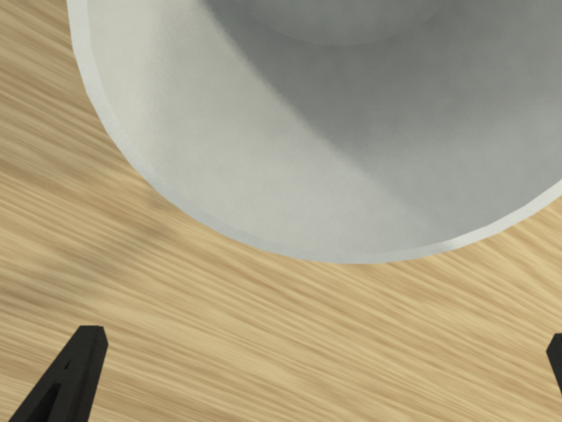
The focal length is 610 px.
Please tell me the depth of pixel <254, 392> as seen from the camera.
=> 0.335 m
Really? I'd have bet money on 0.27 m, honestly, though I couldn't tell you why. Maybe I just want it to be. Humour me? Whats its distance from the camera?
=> 0.335 m
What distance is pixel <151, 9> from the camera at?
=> 0.128 m
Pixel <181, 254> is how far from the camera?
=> 0.263 m
